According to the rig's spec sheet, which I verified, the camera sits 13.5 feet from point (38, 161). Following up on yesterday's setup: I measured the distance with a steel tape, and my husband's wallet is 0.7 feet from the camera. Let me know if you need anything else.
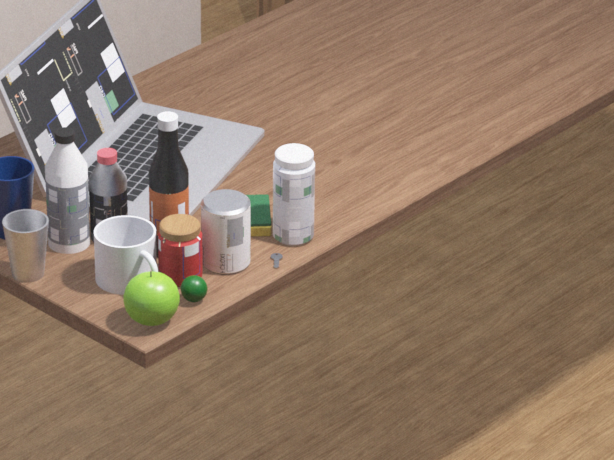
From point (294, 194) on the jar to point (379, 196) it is 0.8 feet.
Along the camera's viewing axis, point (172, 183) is 12.9 feet out.
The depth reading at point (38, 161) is 13.5 feet.
